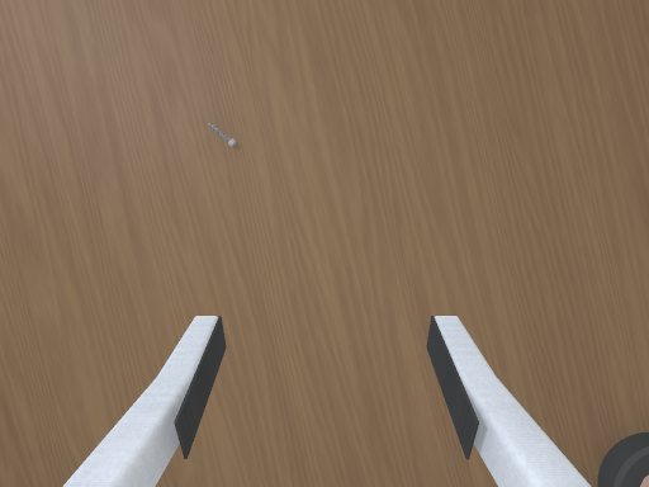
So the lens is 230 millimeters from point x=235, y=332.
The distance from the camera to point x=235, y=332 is 230 millimeters.
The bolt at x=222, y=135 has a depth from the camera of 224 millimeters.
